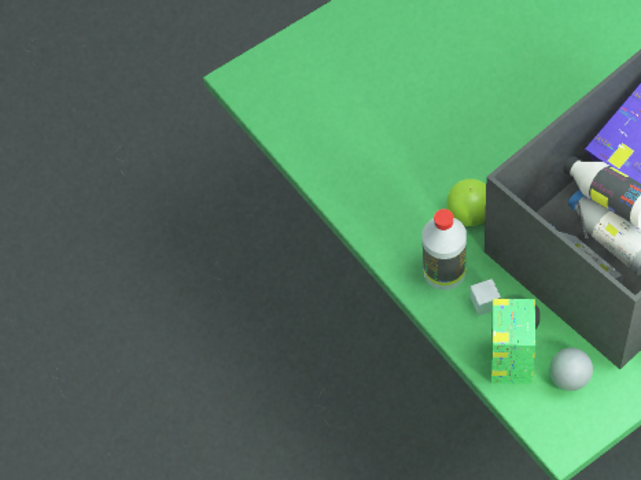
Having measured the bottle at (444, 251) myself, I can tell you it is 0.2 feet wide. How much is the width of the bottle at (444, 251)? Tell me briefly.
It's 0.2 feet, as stated.
